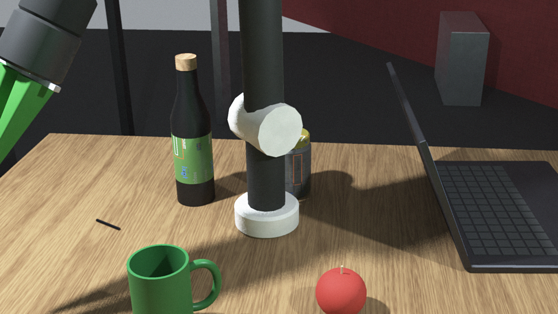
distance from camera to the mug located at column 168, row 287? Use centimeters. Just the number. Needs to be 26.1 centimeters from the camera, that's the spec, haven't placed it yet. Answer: 66.7
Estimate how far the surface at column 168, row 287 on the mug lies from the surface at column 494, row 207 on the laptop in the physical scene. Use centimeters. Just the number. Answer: 52.3
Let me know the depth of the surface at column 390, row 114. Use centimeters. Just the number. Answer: 361.5
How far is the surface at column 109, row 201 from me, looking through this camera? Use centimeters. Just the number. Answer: 100.7
